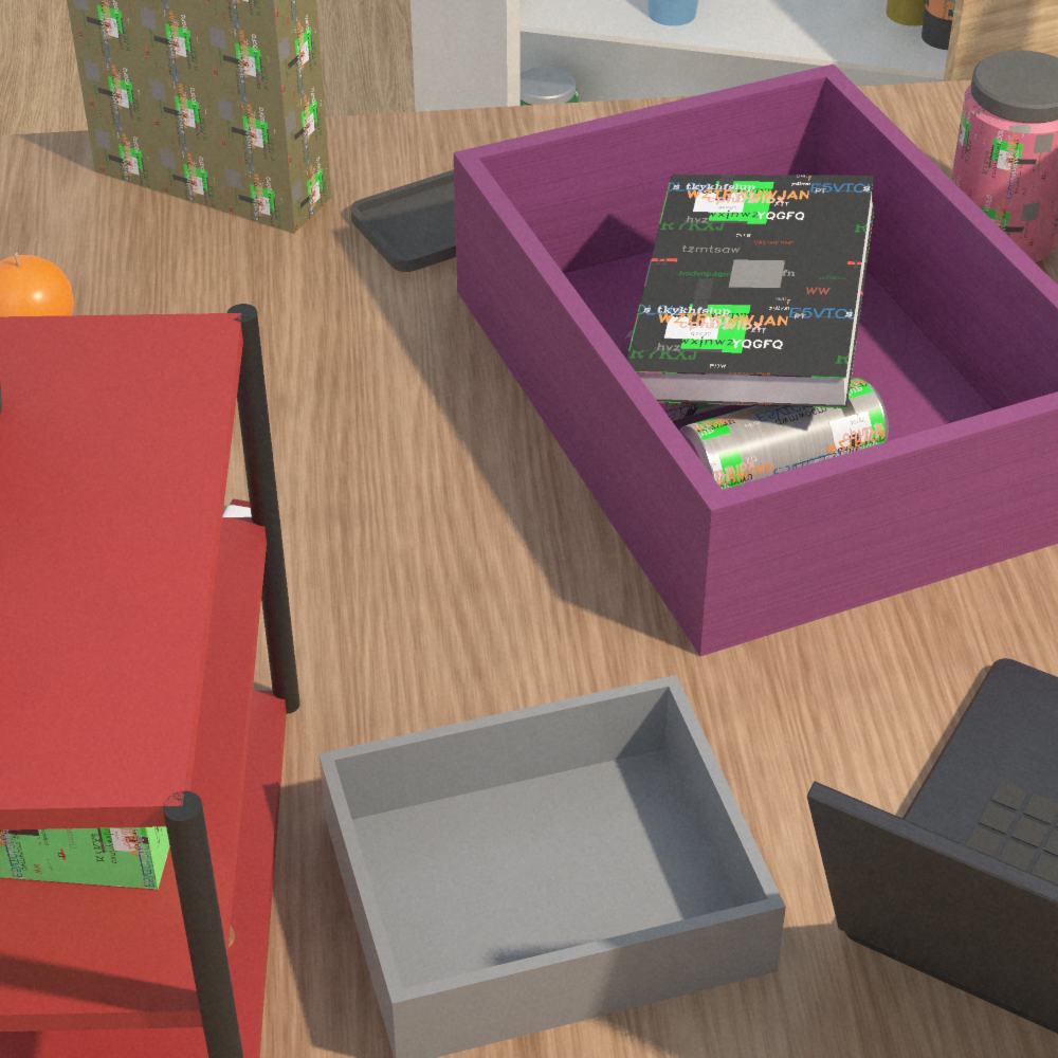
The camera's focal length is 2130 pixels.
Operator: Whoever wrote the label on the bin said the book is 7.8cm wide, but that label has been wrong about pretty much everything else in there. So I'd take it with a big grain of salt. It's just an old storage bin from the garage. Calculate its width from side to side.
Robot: Just about 14.2cm.
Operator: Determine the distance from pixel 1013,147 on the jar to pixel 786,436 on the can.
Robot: Close to 30.8cm.
